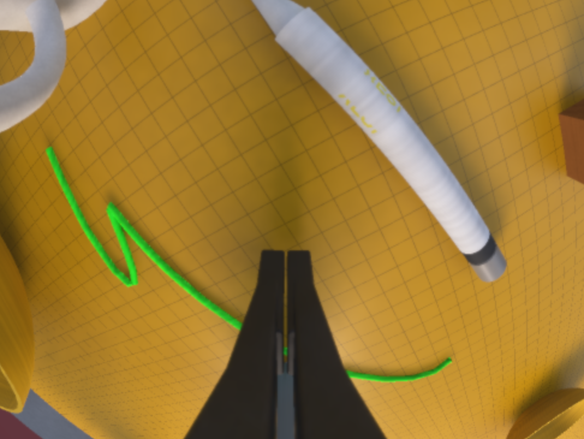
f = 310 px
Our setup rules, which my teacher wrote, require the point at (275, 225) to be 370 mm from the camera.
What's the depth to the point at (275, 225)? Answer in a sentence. The depth is 109 mm.
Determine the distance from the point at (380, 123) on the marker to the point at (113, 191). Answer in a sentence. It comes to 97 mm.
